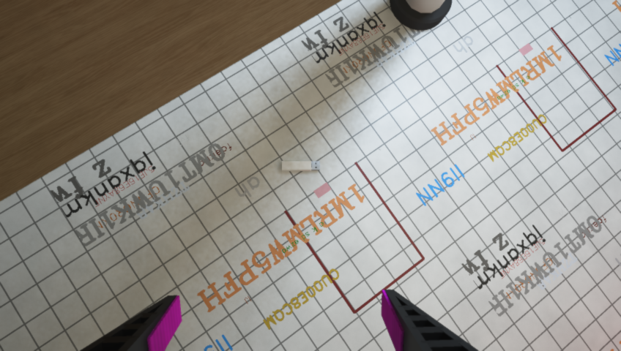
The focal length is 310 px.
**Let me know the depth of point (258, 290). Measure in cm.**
about 39.9cm

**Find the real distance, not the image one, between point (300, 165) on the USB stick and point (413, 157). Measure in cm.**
about 16.2cm

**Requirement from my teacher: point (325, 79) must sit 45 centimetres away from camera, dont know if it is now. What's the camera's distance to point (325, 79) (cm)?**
about 44.6cm

